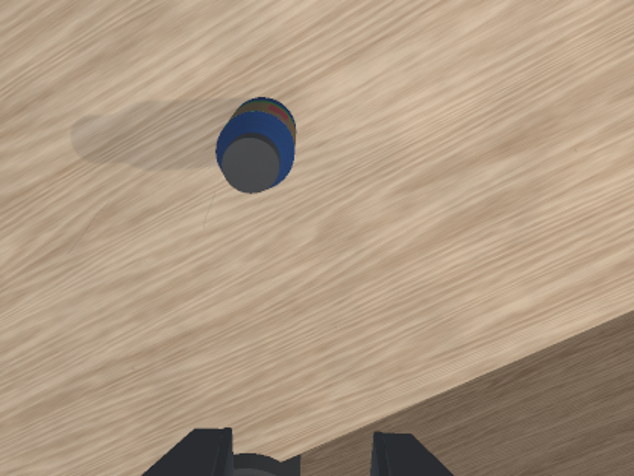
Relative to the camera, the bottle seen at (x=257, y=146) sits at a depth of 28 centimetres.
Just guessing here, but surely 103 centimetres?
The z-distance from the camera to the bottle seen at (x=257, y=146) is 28 centimetres.
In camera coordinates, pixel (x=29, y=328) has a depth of 42 centimetres.
